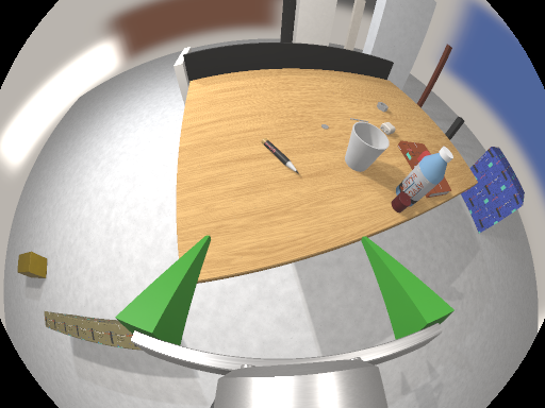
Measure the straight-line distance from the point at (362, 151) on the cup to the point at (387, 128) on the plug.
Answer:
Approx. 25.3 centimeters
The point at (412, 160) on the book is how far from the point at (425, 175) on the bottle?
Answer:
Approx. 17.5 centimeters
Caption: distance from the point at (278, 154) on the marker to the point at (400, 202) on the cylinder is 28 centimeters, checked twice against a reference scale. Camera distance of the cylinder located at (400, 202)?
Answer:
Approx. 31.8 centimeters
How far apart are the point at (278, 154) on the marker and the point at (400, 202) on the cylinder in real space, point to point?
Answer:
28 centimeters
